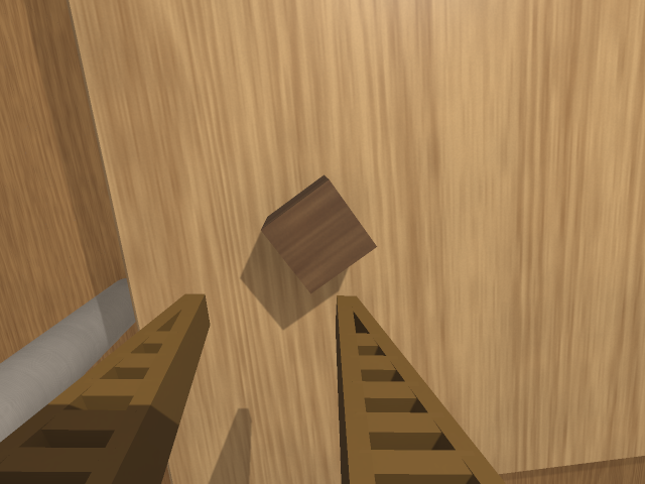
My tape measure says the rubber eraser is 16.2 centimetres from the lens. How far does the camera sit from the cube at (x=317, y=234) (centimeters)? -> 14 cm
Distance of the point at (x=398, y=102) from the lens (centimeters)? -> 16.1 cm
